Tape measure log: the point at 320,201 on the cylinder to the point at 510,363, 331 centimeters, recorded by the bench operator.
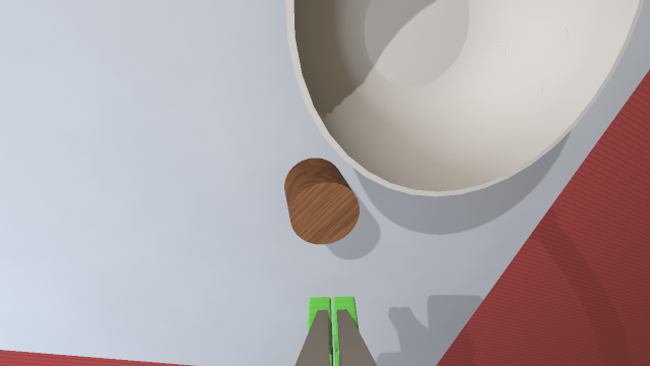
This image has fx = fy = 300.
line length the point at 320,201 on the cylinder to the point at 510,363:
331 centimeters
